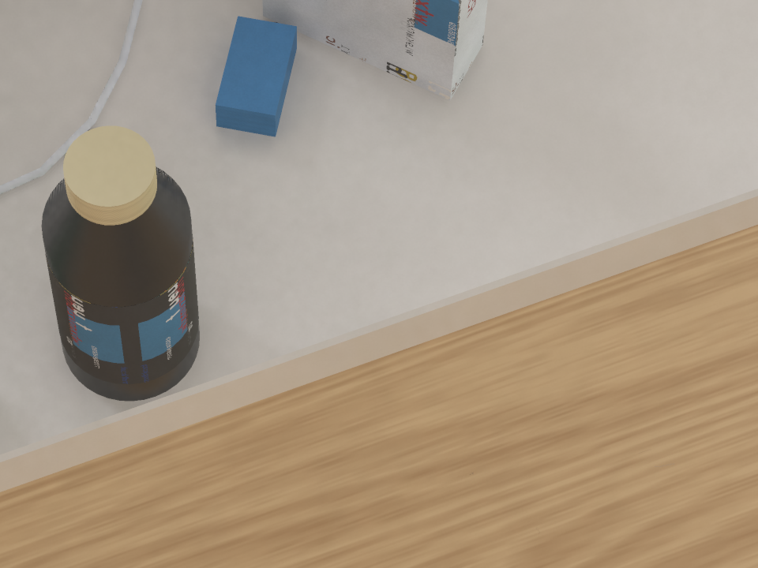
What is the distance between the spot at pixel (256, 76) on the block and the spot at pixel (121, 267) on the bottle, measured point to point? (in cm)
around 15.4 centimeters
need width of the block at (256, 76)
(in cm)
around 2.5 centimeters
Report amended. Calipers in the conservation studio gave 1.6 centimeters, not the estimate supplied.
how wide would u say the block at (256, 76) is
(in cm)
1.6 centimeters
